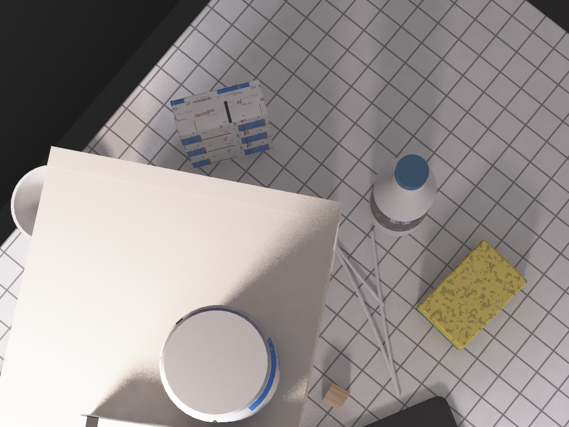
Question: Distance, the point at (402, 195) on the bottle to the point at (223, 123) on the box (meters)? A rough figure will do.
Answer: 0.18 m or so.

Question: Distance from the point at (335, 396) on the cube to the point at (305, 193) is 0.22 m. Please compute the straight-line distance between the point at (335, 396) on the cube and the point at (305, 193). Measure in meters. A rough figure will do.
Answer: The answer is 0.22 m.

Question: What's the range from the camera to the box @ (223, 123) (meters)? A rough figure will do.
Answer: That's 1.36 m.

